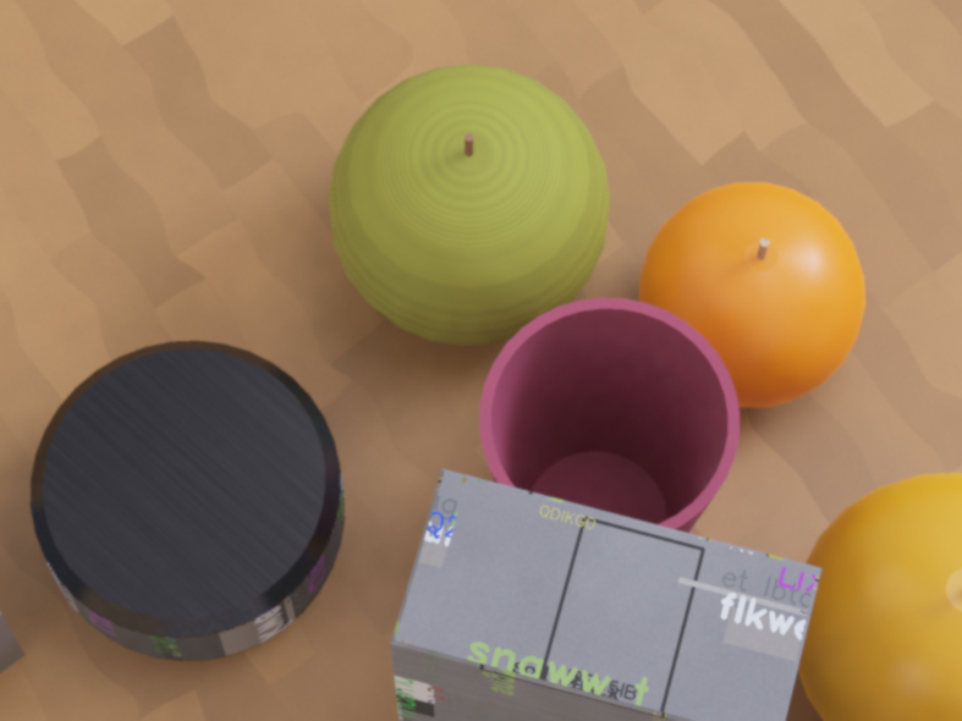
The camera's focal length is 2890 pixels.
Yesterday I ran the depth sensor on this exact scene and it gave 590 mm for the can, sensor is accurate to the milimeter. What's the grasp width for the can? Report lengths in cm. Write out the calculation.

Depth = 59.0 cm (from the question)
Opposite edges: (46, 558), (334, 442)
Span in pixels = sqrt((334 - 46)**2 + (558 - 442)**2) = 310 px
Physical span = depth * span in pixels / focal length = 59.0 * 310 / 2890 = 6.3 cm
